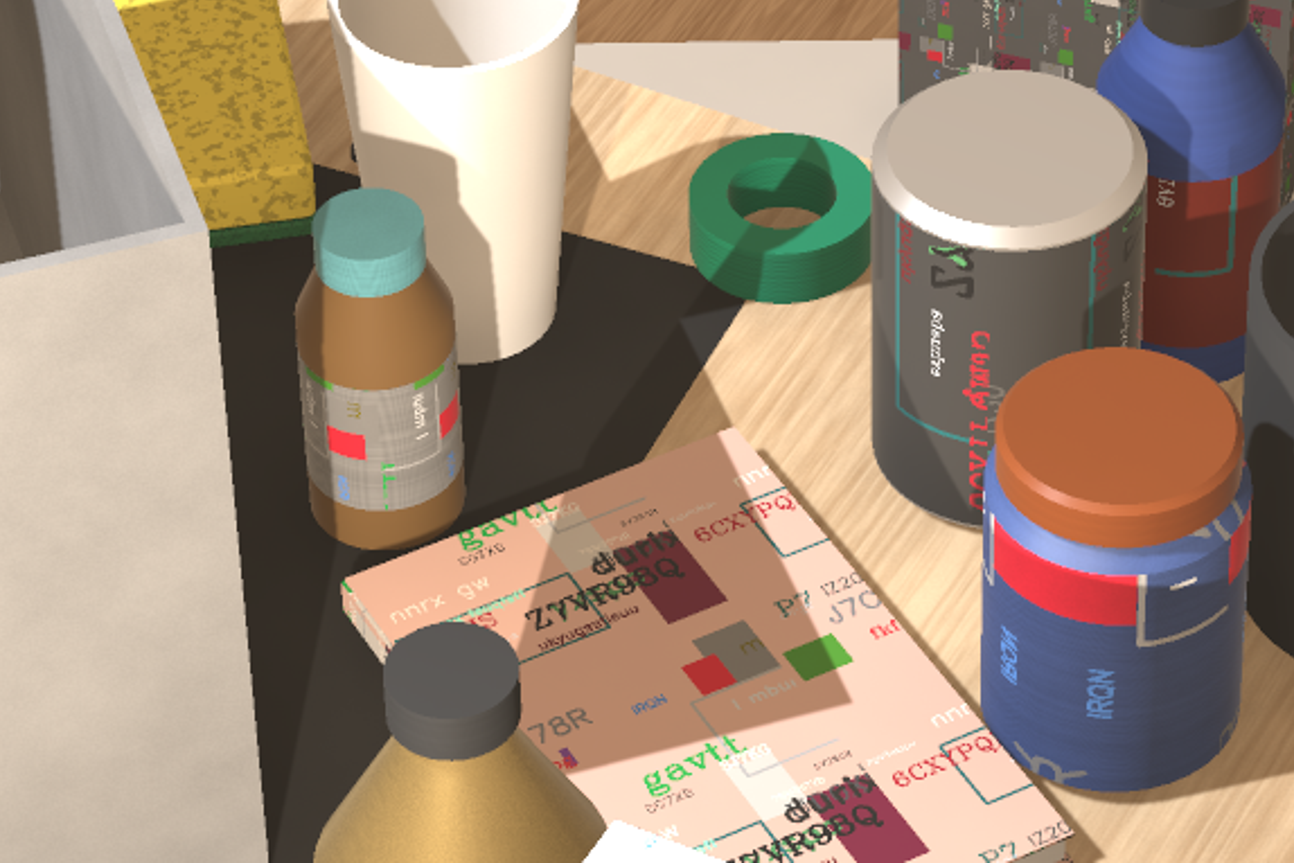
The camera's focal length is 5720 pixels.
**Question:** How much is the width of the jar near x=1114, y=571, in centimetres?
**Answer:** 7

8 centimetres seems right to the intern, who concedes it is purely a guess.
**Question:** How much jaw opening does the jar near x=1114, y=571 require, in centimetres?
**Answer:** 7

